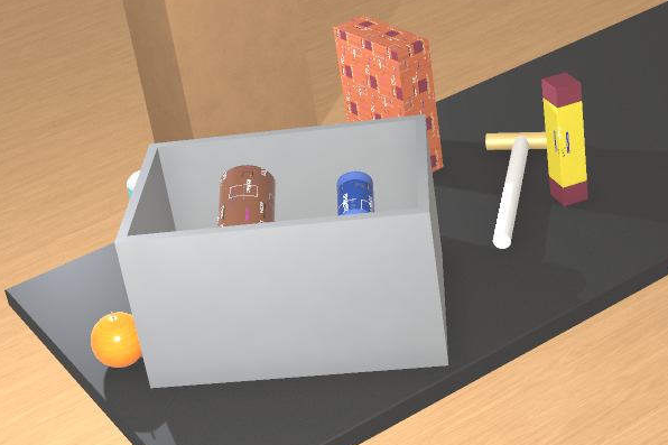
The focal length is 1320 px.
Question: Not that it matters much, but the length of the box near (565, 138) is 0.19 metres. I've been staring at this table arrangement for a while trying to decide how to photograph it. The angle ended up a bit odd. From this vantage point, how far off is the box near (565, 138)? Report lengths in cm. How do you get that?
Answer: True size = 19.0 cm (as stated)
Endpoints: (560, 74), (570, 203)
Apparent size = √((570 − 560)² + (203 − 74)²) = 129 px
Distance = focal length × true size ÷ apparent size = 1320 × 19.0 ÷ 129 = 194.4 cm
